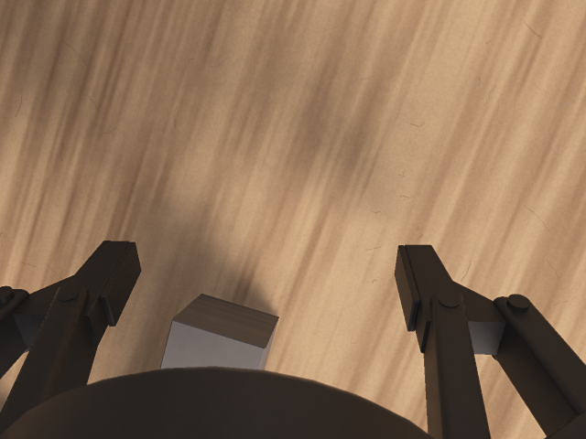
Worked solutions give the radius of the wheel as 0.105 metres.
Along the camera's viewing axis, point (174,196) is 0.154 metres out.
